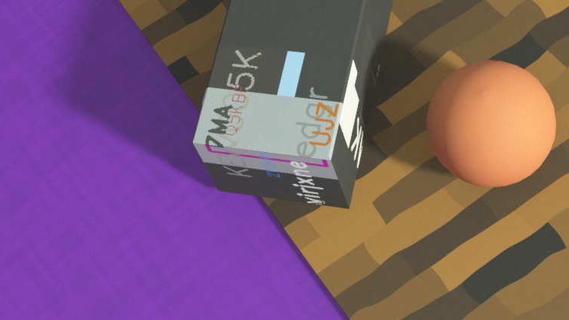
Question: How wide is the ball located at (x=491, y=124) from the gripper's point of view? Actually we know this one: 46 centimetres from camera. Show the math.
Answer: Distance ≈ 46.0 cm, as given
Opposite edges: (426, 123), (555, 123)
Span in pixels = 555 - 426 = 129 px
Focal length ≈ 1480 px
Physical span = distance · span in pixels / focal length = 46.0 · 129 / 1480 = 4.0 cm
